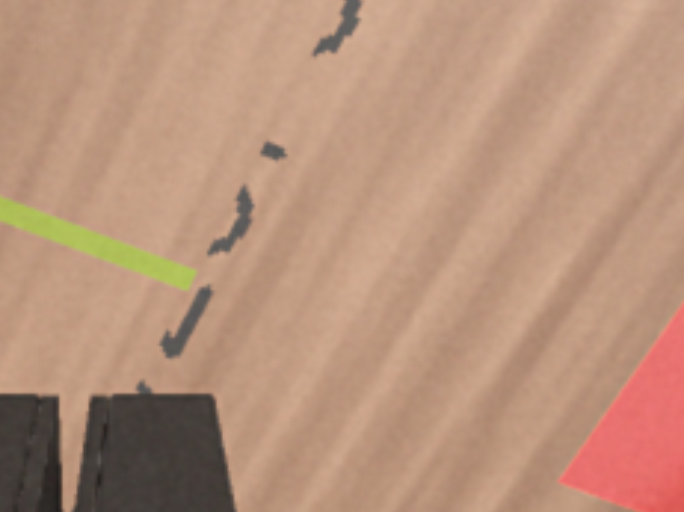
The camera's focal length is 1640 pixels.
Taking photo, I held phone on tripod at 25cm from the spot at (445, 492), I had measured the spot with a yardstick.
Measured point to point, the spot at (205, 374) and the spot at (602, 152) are 6.3cm apart.
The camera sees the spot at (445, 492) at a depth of 25cm.
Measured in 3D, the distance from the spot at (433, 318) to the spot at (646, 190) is 3.4cm.
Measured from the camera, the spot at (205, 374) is 23.4cm away.
